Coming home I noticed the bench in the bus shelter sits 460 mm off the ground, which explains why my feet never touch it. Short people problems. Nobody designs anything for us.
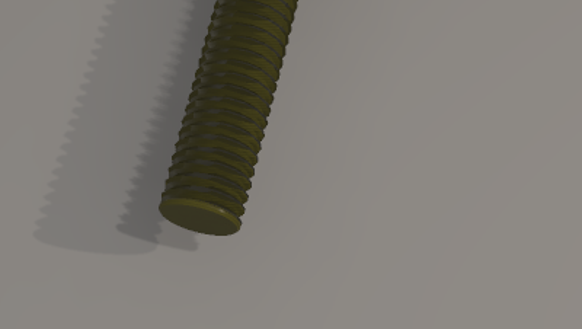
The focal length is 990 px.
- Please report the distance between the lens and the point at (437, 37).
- 279 mm
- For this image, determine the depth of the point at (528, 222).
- 268 mm
